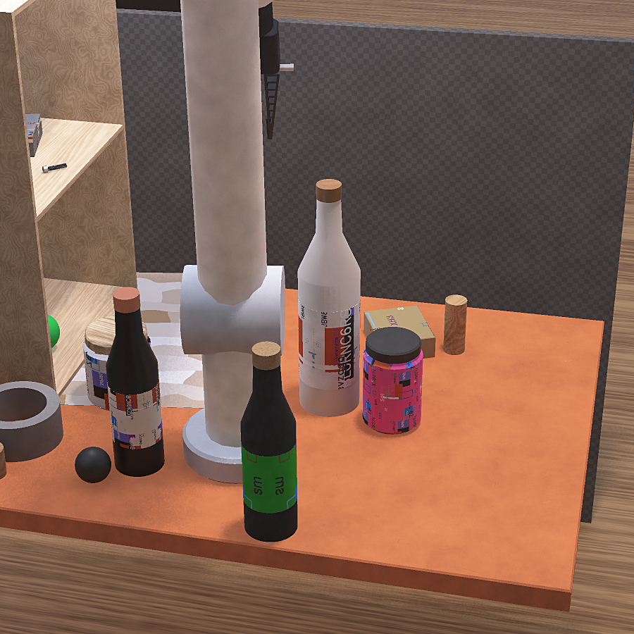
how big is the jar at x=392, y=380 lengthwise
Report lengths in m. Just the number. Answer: 0.13
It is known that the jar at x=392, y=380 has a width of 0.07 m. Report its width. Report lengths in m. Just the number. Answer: 0.07
